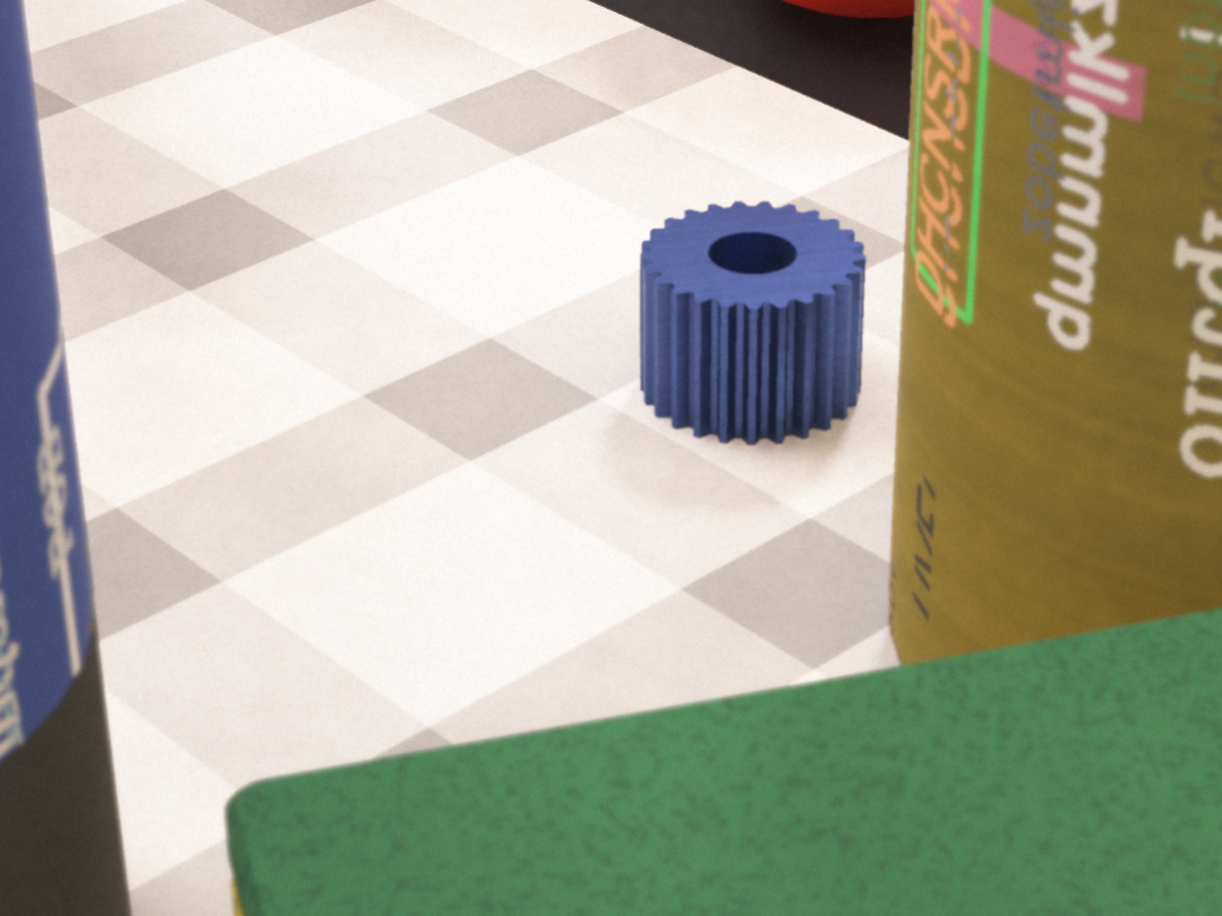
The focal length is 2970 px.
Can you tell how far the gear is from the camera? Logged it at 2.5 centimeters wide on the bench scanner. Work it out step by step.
Actual span = 2.5 cm (from the question)
Endpoints: (640, 322), (863, 322)
Apparent span = 863 - 640 = 223 px
Distance from the camera = focal length * actual span / apparent span = 2970 * 2.5 / 223 = 33.3 cm
